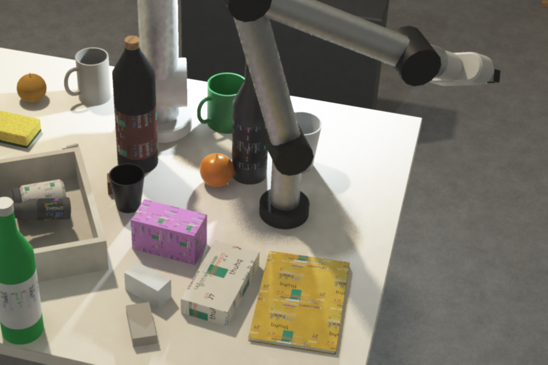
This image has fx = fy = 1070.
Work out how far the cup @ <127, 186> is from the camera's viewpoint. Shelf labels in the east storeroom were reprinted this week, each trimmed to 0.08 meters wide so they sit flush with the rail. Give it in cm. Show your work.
Actual span ≈ 10.0 cm
Edges: (126, 163), (126, 212)
Span in the image = 212 − 163 = 49 px
Depth = focal length × actual span ÷ span in the image = 1070 × 10.0 ÷ 49 = 218.4 cm
